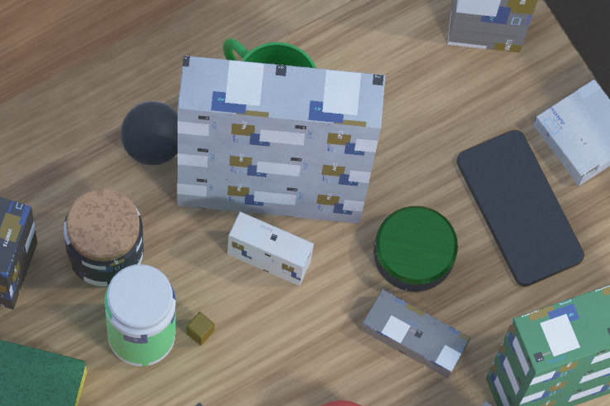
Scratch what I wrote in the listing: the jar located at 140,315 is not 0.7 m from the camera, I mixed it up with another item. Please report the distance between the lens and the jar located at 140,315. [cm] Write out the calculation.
Actual size ≈ 6.7 cm
Edge pixels: (106, 315), (174, 315)
Size in pixels = 174 - 106 = 68 px
Focal length ≈ 2640 px
Depth = focal length · actual size / size in pixels = 2640 · 6.7 / 68 = 260.1 cm
